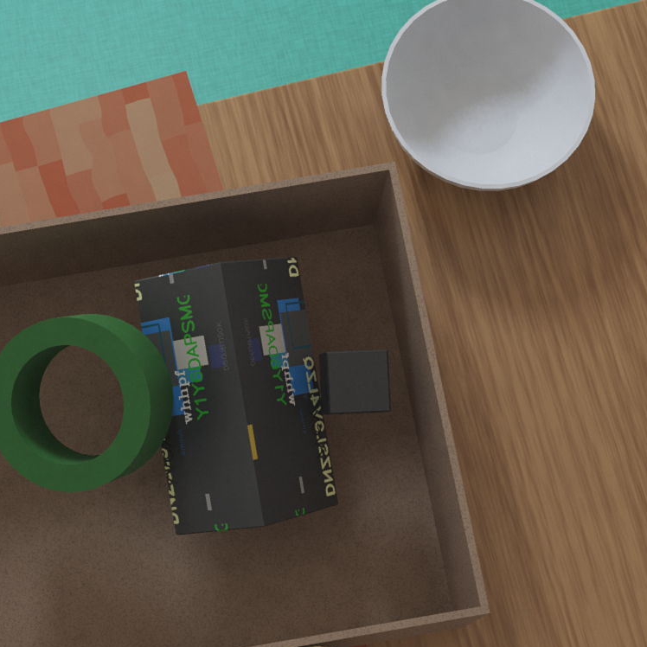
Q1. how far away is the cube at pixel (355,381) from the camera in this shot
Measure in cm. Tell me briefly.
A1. The z-distance from the camera to the cube at pixel (355,381) is 108.7 centimetres.

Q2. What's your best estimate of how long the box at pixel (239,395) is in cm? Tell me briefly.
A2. The longest visible dimension of the box at pixel (239,395) is 16.8 centimetres.

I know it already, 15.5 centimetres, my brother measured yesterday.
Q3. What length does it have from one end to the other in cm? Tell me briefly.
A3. The longest visible dimension of the box at pixel (239,395) is 15.5 centimetres.

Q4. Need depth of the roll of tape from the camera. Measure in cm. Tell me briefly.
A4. The roll of tape sits 100.5 centimetres from the camera.

